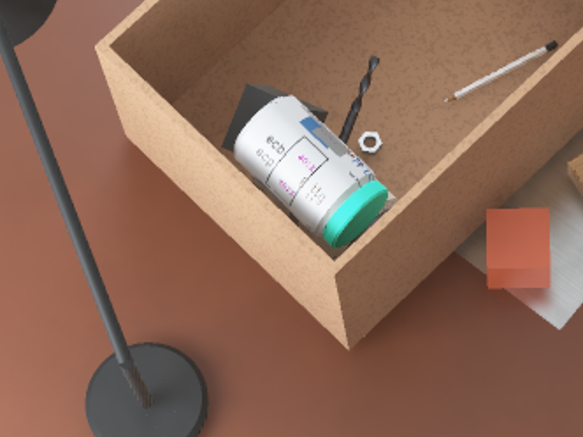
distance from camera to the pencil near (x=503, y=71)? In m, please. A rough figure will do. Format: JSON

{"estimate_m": 2.9}

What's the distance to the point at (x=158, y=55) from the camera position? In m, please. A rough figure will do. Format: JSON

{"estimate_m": 2.8}

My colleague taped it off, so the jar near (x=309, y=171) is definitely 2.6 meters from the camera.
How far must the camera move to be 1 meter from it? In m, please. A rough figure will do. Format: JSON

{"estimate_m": 1.6}

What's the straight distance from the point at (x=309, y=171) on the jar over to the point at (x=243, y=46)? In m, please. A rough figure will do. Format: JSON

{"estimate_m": 0.3}

